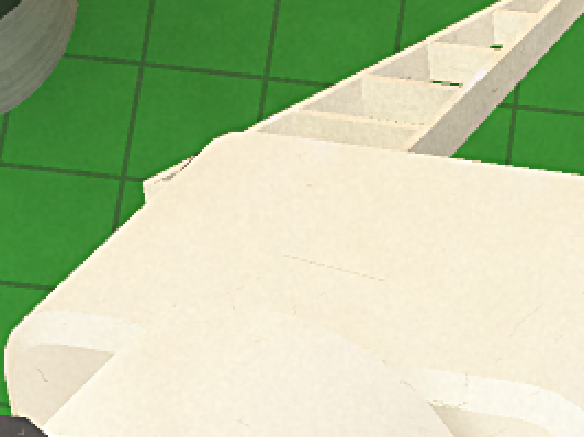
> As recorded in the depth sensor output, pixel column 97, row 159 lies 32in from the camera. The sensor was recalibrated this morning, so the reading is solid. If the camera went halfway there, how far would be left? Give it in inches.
That would be 16in.
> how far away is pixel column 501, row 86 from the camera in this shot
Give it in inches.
That's 24.7in.
